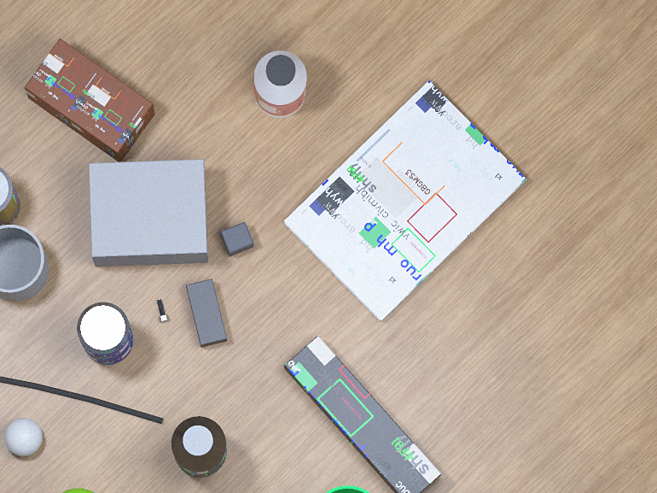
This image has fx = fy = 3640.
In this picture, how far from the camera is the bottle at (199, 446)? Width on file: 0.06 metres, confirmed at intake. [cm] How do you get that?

True size ≈ 6.0 cm (as stated)
Edge pixels: (171, 446), (226, 446)
Size in pixels = 226 - 171 = 55 px
Depth = focal length · true size / size in pixels = 3640 · 6.0 / 55 = 397.1 cm
